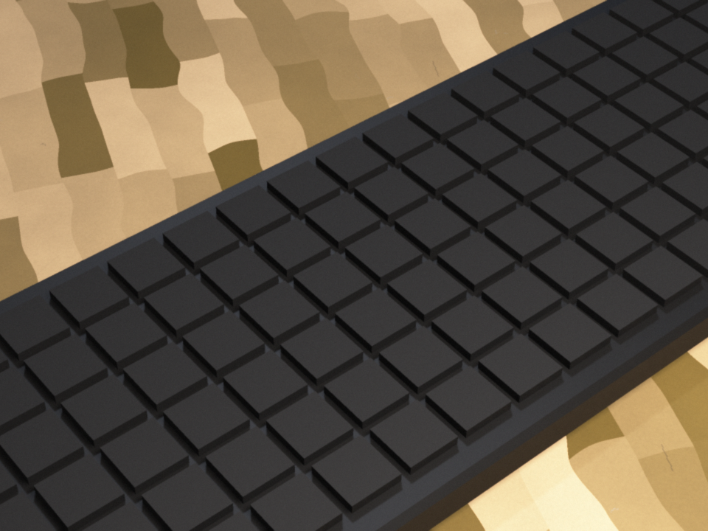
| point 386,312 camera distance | 39.6 cm. |
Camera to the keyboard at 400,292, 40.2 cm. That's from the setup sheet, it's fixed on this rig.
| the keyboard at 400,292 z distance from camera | 40.2 cm. |
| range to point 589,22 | 50.1 cm. |
